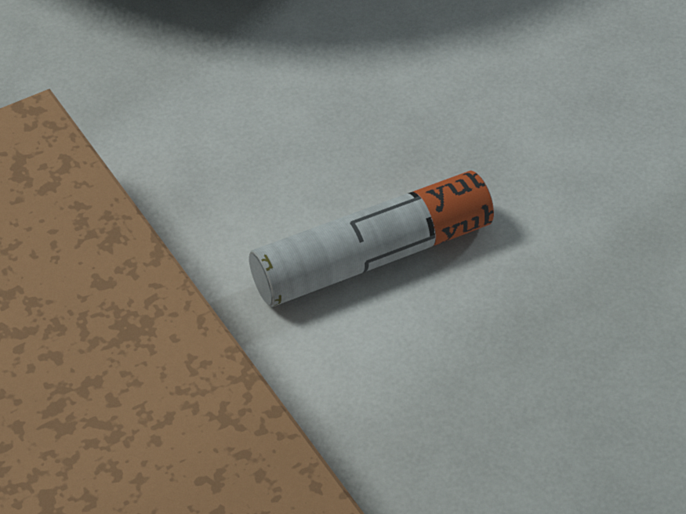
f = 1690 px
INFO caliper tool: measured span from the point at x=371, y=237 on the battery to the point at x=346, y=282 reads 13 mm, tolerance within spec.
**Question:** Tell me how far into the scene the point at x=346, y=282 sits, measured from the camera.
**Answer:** 370 mm.

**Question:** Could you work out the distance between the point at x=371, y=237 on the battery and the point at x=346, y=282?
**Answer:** 13 mm.

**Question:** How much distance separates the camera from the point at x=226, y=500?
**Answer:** 302 mm.

